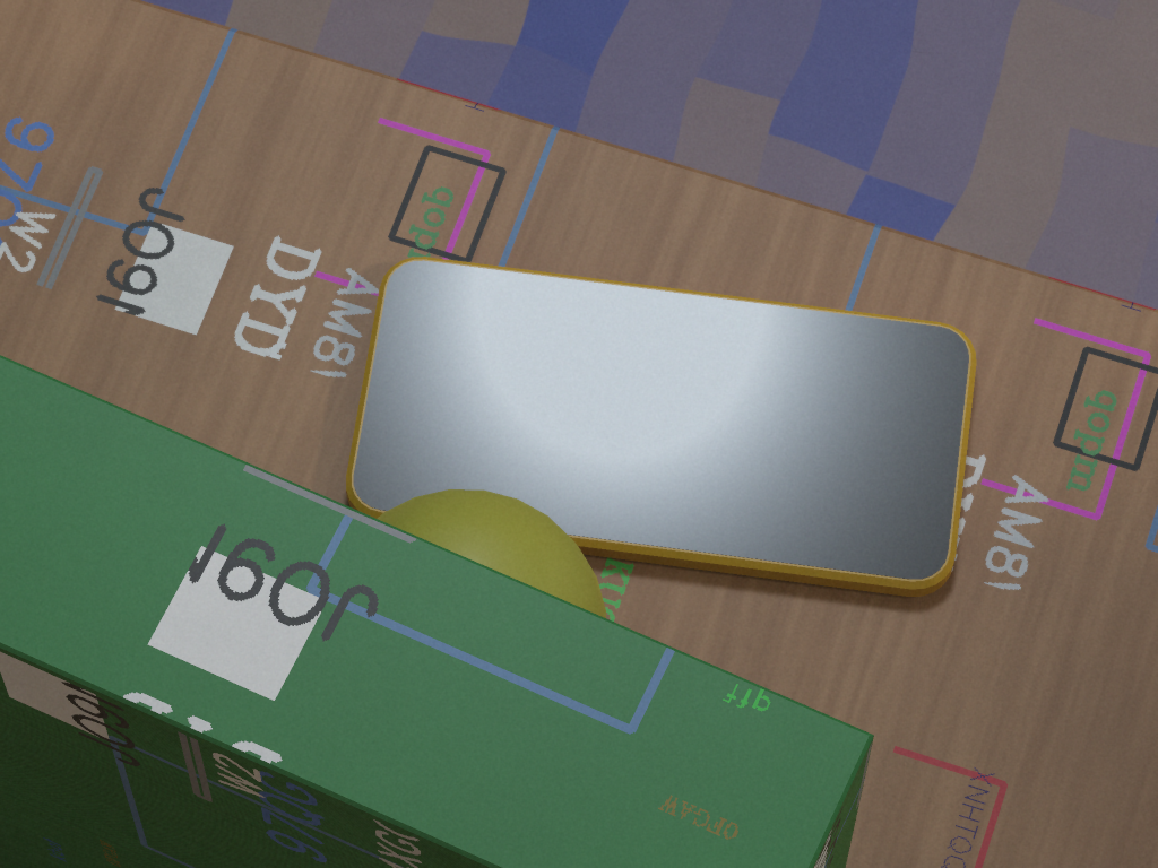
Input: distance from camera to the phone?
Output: 0.996m.
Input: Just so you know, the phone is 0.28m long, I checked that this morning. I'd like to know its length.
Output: 0.28m.
